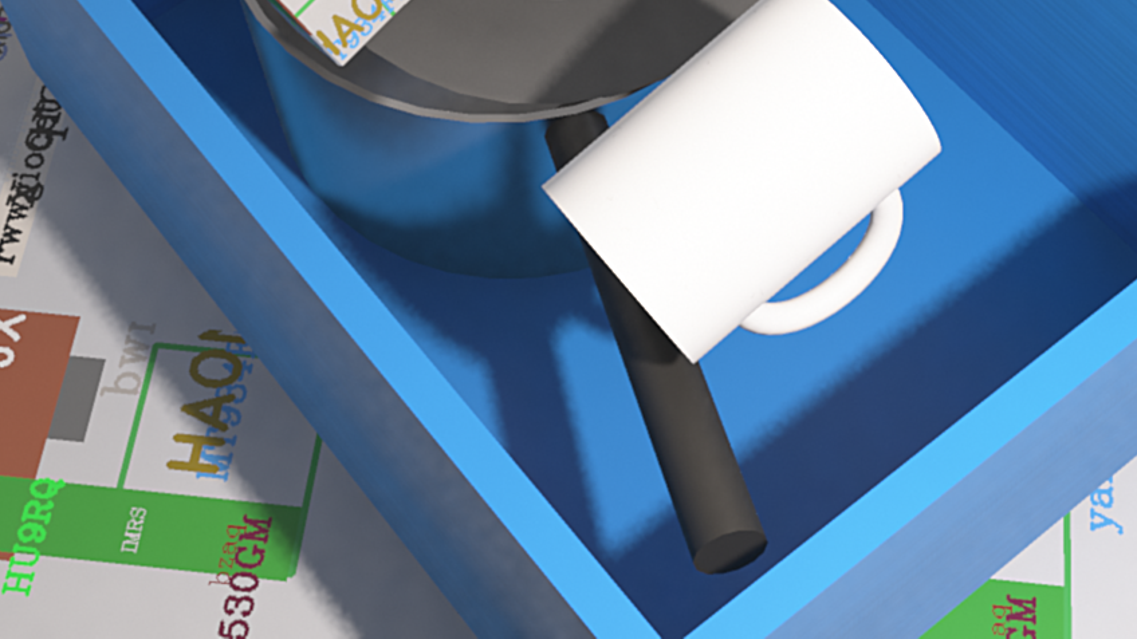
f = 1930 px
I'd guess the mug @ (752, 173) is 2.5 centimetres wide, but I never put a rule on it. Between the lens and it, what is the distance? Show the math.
Actual size ≈ 9.2 cm
Endpoints: (635, 295), (894, 73)
Apparent size = √((894 − 635)² + (295 − 73)²) = 341 px
Depth = focal length × actual size / apparent size = 1930 × 9.2 / 341 = 52.1 cm
